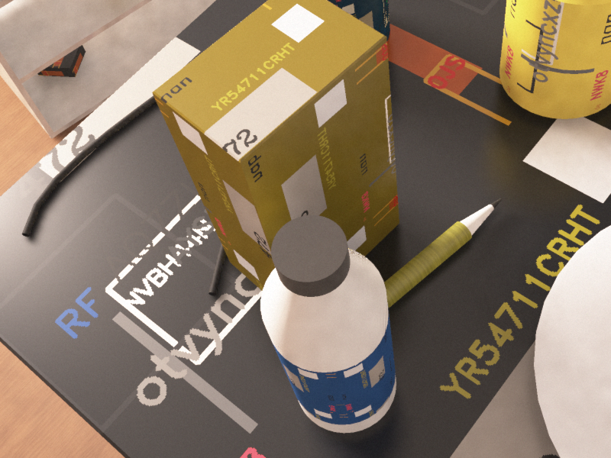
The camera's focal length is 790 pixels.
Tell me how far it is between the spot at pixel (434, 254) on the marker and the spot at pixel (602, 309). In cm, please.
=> about 9.5 centimeters
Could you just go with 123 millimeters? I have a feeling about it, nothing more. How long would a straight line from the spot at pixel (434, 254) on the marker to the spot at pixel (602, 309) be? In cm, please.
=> about 9.5 centimeters
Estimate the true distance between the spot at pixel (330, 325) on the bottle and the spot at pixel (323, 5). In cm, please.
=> about 14.8 centimeters
